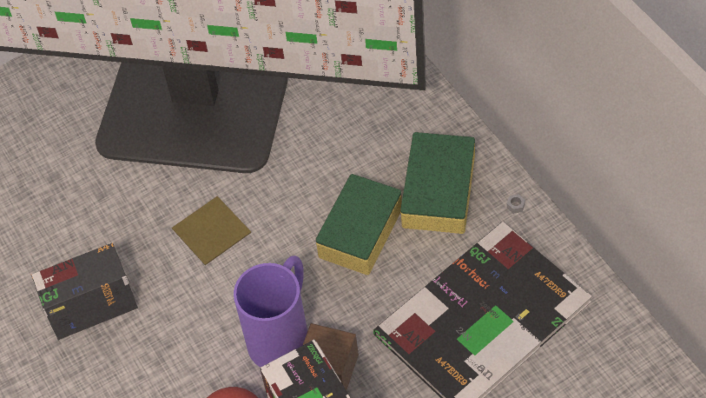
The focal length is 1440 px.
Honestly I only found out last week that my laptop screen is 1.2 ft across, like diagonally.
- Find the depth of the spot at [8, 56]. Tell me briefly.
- Looks like 10 ft.
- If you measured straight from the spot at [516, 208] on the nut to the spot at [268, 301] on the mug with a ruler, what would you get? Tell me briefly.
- About 1 ft.
